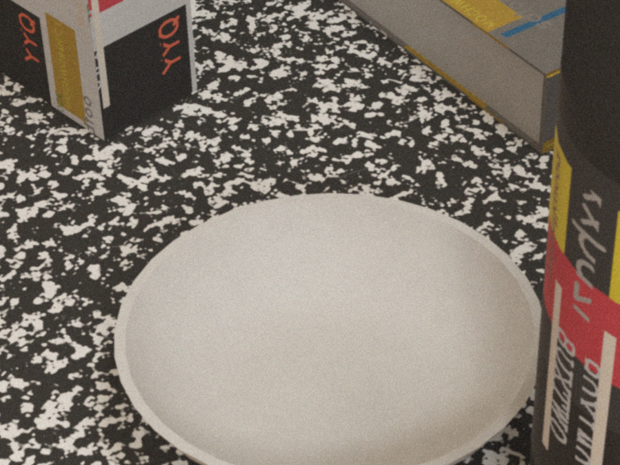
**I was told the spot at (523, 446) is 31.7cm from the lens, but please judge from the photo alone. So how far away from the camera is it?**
about 49.6cm

